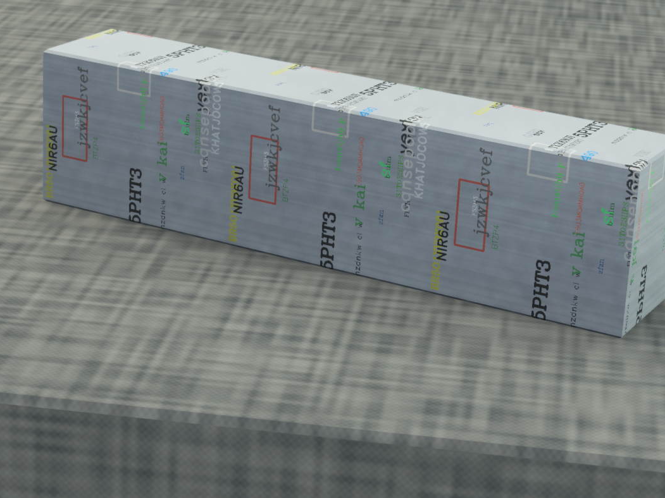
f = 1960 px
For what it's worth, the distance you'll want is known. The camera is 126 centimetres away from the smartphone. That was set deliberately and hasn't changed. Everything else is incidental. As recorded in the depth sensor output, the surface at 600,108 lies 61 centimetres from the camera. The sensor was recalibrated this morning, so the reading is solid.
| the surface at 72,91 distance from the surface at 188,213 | 4 centimetres. |
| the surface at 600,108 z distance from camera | 61 centimetres. |
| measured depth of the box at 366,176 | 45 centimetres. |
